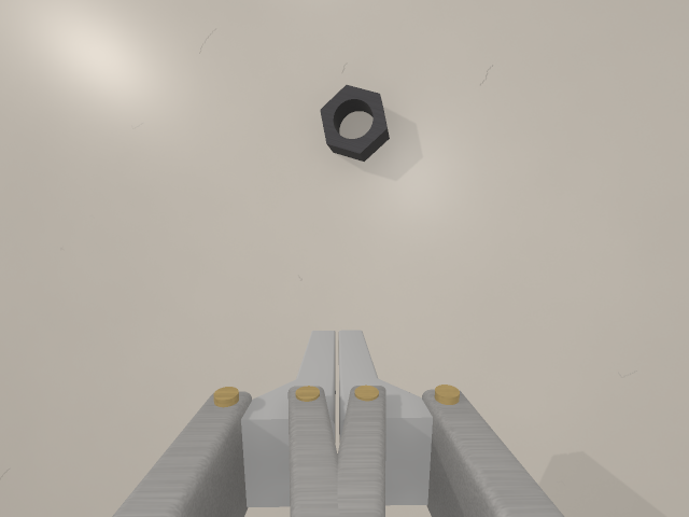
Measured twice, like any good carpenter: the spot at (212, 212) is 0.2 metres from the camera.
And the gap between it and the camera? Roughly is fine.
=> 0.2 metres
